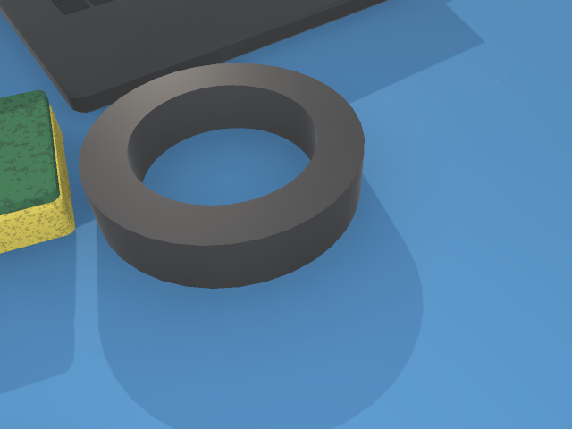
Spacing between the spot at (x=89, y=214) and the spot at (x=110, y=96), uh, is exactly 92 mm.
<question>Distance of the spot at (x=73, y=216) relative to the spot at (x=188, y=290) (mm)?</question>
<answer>74 mm</answer>
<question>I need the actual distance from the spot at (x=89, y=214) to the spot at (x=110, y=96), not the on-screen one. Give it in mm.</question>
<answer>92 mm</answer>
